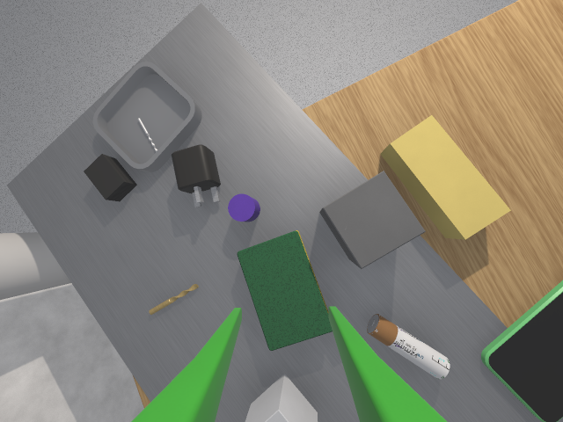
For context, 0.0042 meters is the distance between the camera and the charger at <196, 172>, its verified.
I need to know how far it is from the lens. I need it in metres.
0.0042 meters can't be right. It looks like about 0.231 meters.
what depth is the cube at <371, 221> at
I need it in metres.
0.183 meters.
